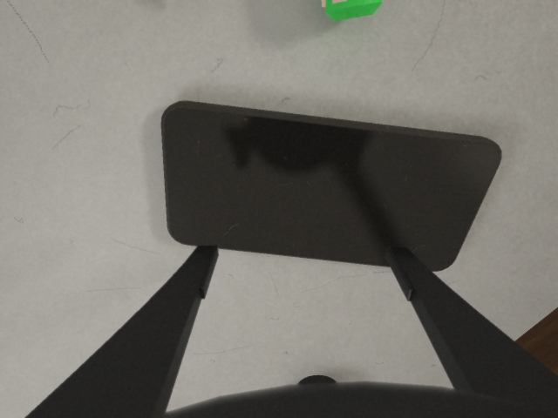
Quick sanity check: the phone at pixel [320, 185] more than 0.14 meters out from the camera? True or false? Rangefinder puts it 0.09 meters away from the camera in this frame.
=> False
